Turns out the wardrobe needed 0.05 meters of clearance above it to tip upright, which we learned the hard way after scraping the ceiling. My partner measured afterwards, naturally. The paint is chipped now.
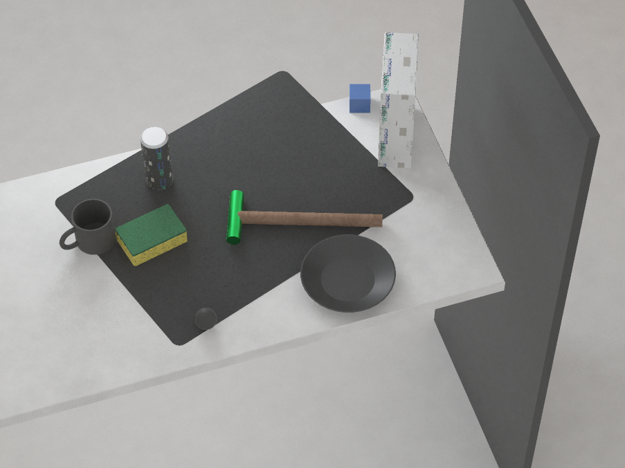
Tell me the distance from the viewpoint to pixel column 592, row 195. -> 4.35 meters
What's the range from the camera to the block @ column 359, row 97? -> 3.25 meters
